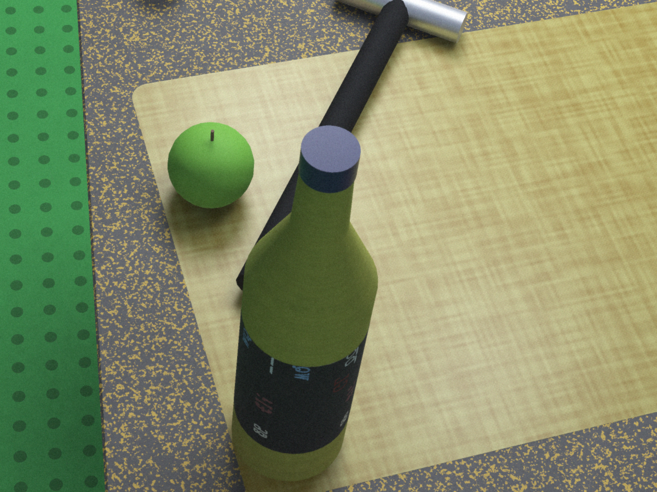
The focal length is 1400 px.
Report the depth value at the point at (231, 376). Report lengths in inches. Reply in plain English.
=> Relative to the camera, the point at (231, 376) sits at a depth of 37.8 in.
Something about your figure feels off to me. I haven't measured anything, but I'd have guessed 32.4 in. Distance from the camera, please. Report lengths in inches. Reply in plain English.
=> The point at (231, 376) is at a depth of 37.8 in.
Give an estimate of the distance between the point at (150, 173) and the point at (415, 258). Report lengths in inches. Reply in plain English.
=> From the point at (150, 173) to the point at (415, 258) it is 8.3 in.
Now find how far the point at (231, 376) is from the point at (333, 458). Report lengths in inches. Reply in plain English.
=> Measured point to point, the point at (333, 458) and the point at (231, 376) are 3.7 in apart.
